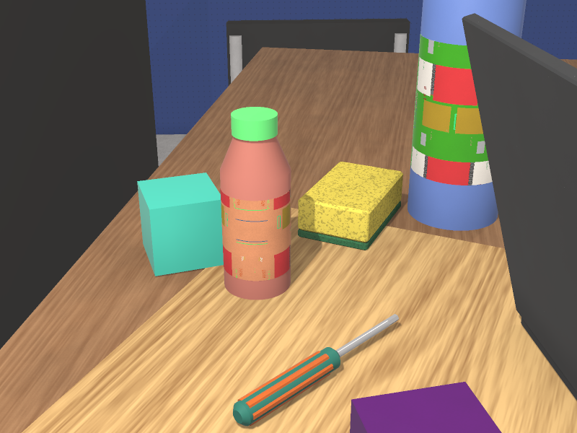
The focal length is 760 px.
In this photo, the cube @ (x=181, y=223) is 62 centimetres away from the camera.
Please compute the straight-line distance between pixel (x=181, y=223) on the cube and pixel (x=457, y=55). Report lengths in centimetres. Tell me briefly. 27.3 cm
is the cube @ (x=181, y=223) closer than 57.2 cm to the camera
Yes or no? no
